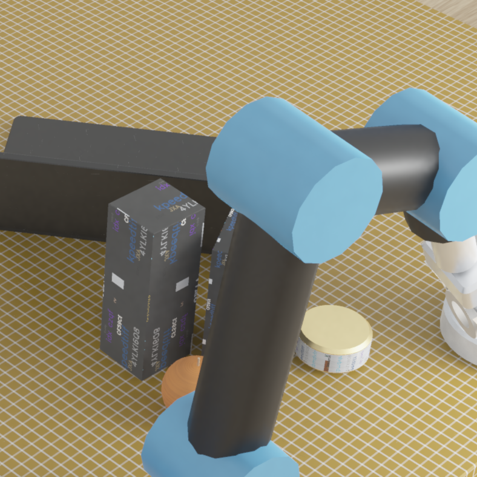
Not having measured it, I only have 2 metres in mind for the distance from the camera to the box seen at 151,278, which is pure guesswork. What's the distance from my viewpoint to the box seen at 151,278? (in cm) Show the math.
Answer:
Physical size ≈ 10.0 cm
Edge pixels: (104, 275), (197, 284)
Size in the image = √((197 - 104)² + (284 - 275)²) = 93 px
Focal length ≈ 1810 px
Depth = focal length × physical size / size in the image = 1810 × 10.0 / 93 = 194.6 cm
